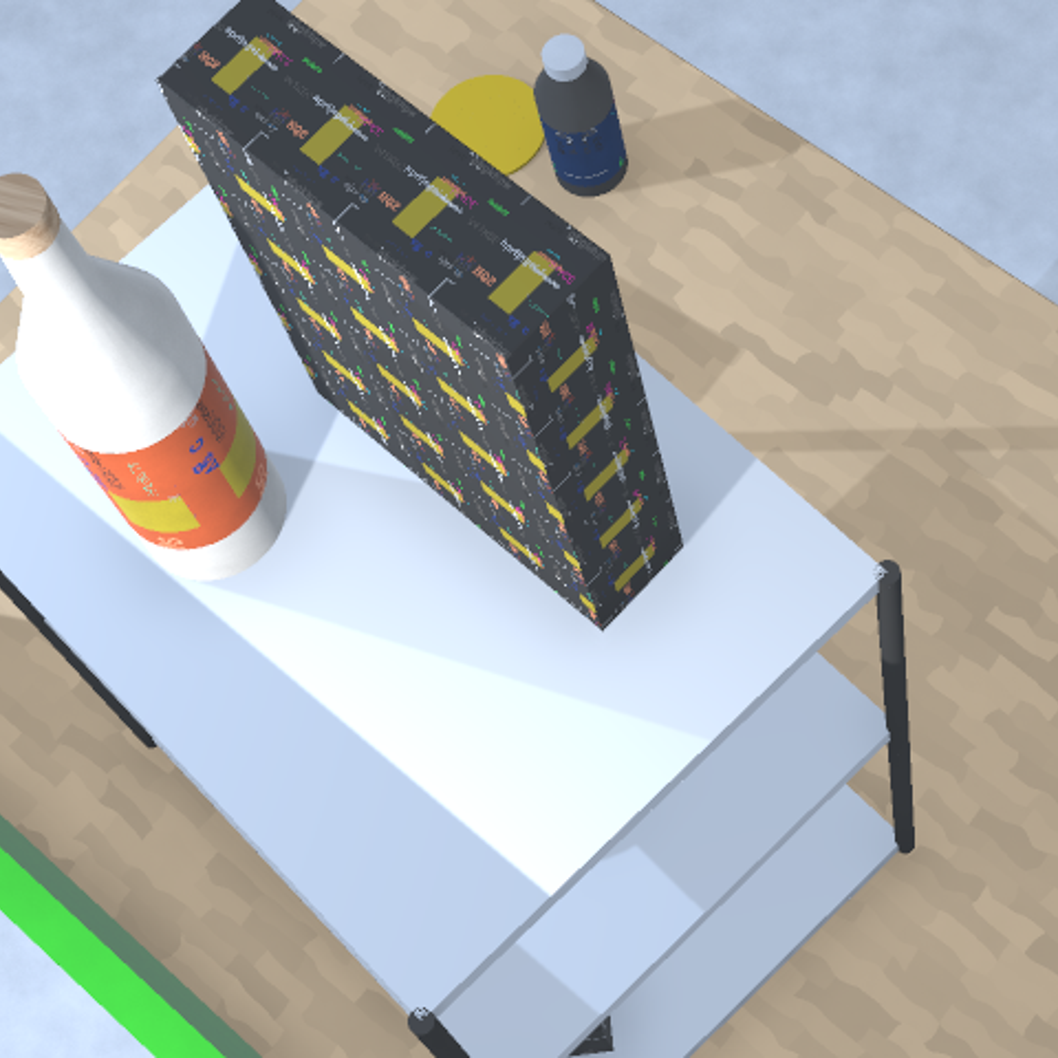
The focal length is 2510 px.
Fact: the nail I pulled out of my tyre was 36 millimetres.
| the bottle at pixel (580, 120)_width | 53 millimetres |
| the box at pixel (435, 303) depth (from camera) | 962 millimetres |
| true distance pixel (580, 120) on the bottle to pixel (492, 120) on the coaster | 145 millimetres |
